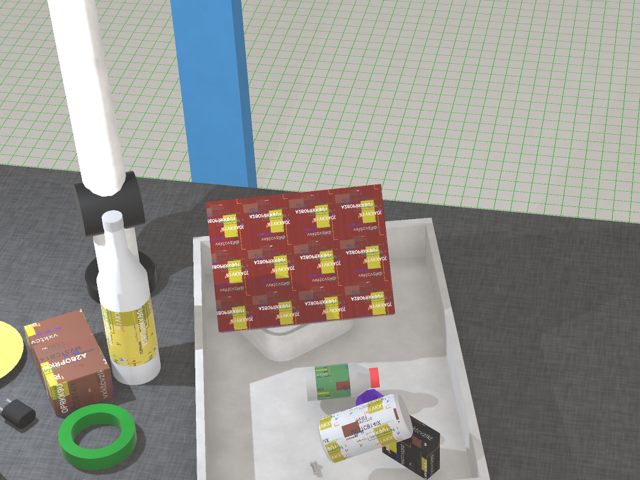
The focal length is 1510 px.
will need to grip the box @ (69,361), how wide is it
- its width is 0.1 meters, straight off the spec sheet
0.1 meters
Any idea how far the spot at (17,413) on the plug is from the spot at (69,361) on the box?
approximately 0.11 meters
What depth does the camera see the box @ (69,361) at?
approximately 2.29 meters
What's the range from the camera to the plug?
approximately 2.26 meters
